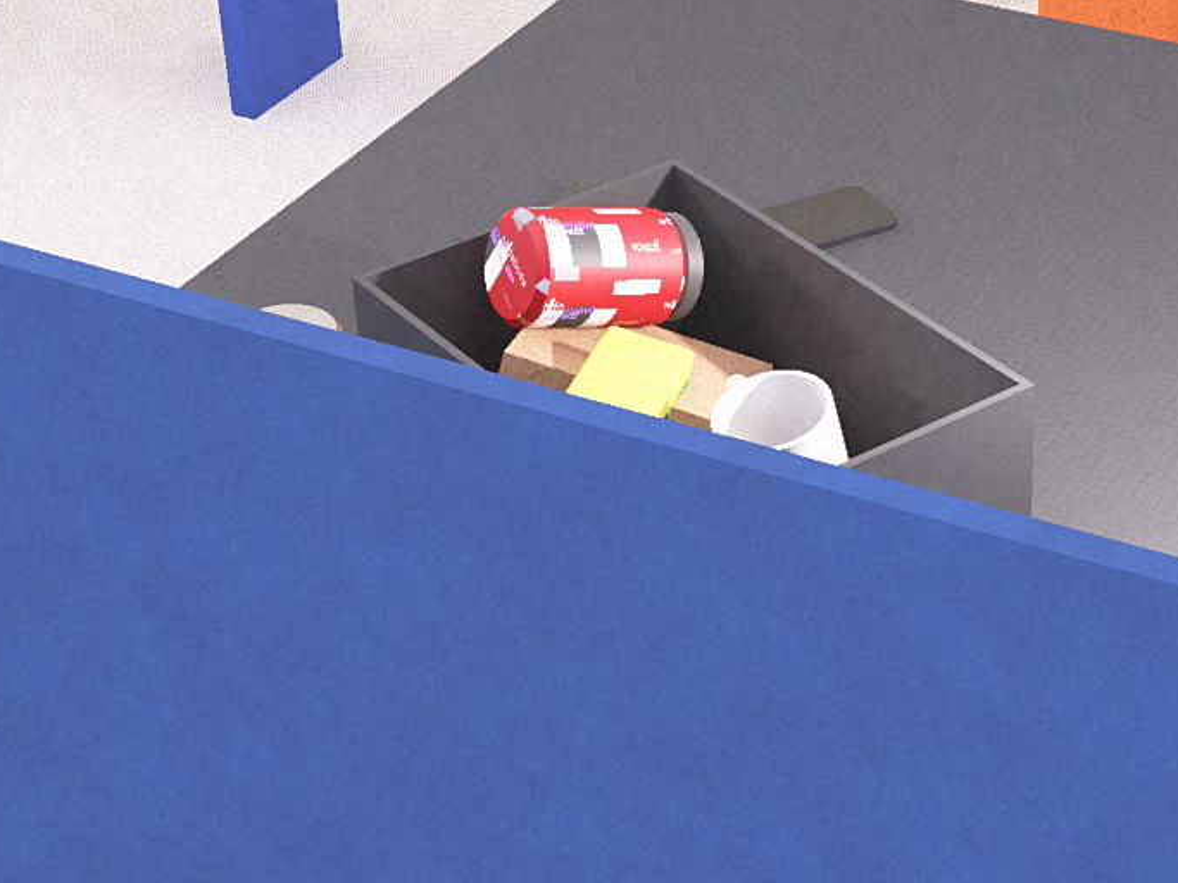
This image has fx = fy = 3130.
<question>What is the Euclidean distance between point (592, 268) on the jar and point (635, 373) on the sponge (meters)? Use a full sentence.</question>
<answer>The Euclidean distance from point (592, 268) on the jar to point (635, 373) on the sponge measures 0.09 meters.</answer>
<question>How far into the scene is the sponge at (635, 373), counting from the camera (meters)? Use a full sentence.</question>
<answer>The z-distance from the camera to the sponge at (635, 373) is 1.99 meters.</answer>
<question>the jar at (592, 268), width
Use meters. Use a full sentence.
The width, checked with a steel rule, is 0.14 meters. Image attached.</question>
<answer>Edge to edge, the jar at (592, 268) spans 0.14 meters.</answer>
